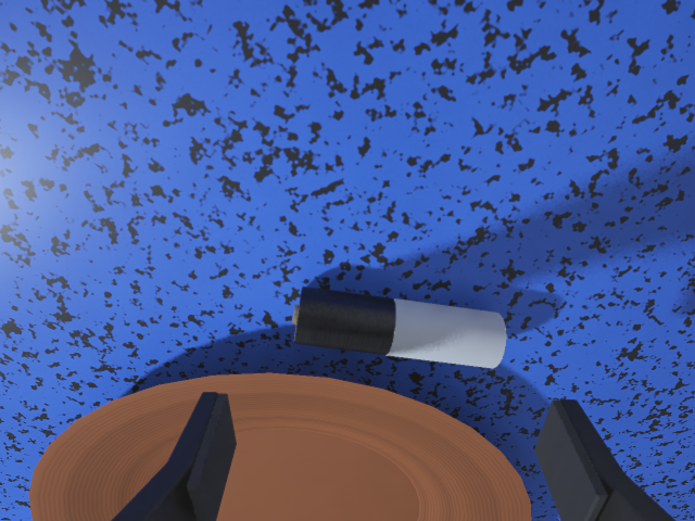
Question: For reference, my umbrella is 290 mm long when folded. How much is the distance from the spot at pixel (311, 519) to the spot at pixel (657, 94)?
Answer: 217 mm.

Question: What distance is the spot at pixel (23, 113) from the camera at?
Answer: 118 mm.

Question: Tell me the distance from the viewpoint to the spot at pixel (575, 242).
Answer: 138 mm.

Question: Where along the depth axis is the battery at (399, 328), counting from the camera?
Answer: 135 mm.

